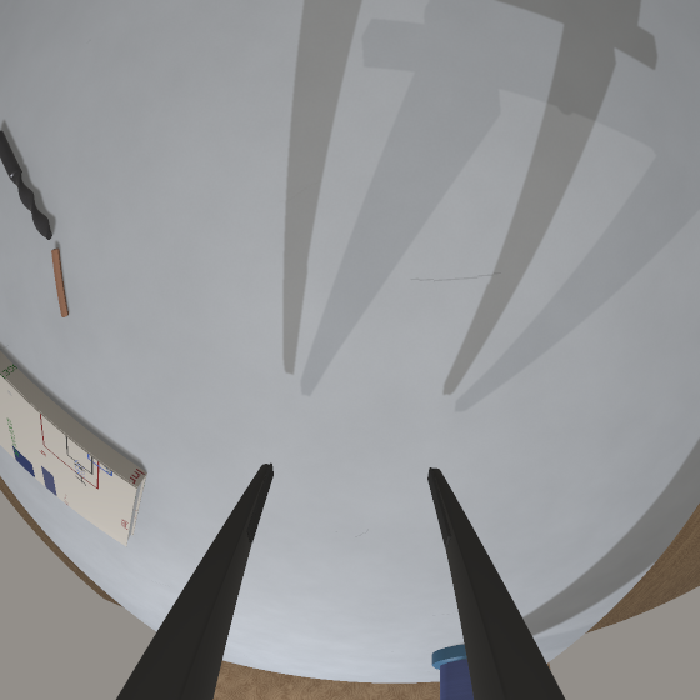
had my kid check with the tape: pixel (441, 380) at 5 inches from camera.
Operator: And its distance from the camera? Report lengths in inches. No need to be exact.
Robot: 5 inches
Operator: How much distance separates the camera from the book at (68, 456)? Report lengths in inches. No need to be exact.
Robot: 7 inches
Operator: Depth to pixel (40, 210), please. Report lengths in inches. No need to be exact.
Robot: 4 inches
